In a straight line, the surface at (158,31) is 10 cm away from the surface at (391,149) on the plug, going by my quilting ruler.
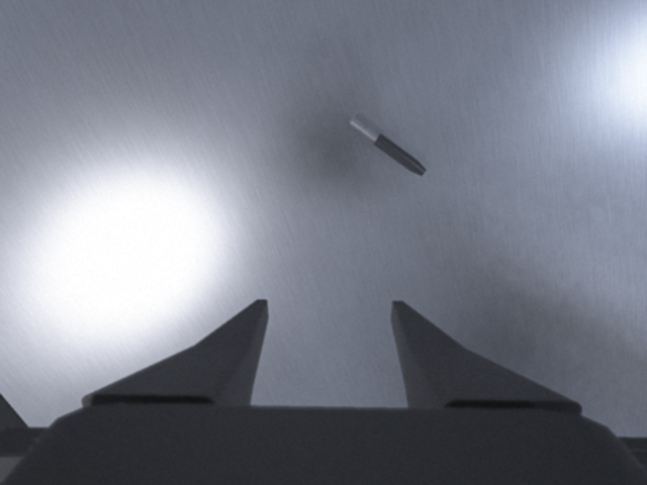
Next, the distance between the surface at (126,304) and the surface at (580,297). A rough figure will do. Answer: 22 cm
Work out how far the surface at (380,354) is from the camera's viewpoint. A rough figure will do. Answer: 20 cm
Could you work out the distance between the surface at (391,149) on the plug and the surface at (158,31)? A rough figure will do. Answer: 10 cm
